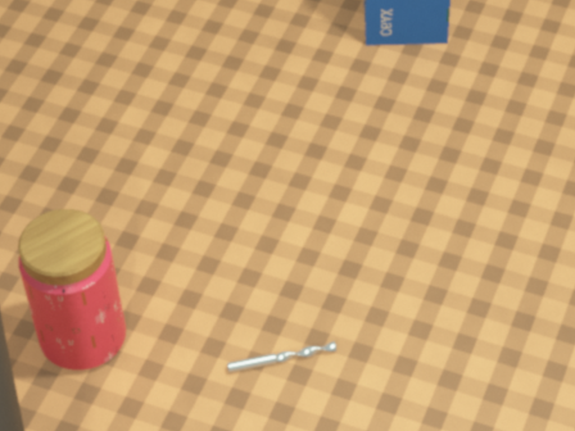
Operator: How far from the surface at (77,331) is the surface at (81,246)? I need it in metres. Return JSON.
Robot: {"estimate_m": 0.074}
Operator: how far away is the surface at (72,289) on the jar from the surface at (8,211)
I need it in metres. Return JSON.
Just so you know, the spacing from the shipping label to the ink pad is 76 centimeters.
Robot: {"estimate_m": 0.212}
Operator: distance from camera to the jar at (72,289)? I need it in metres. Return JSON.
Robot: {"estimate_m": 1.174}
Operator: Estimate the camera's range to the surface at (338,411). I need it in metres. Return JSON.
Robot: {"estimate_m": 1.225}
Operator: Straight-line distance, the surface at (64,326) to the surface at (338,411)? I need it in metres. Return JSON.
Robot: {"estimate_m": 0.216}
